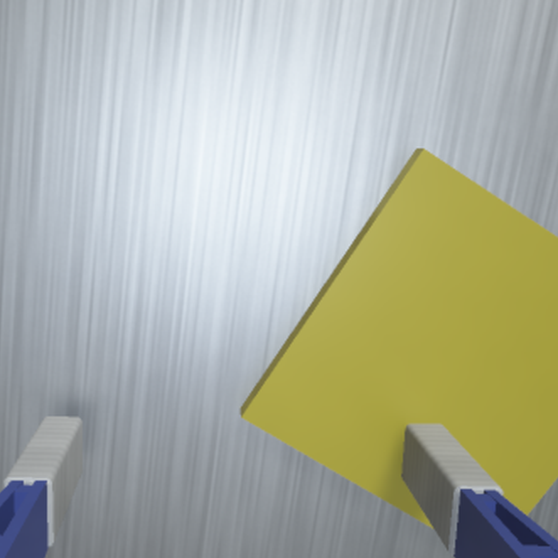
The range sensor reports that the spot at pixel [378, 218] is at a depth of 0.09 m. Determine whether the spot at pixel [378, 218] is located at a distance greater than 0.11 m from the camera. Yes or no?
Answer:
No.
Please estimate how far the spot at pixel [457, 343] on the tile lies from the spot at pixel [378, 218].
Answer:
0.03 m.
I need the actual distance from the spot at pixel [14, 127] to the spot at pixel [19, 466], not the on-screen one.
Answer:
0.05 m.
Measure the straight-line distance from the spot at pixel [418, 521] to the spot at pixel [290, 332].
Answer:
0.05 m.
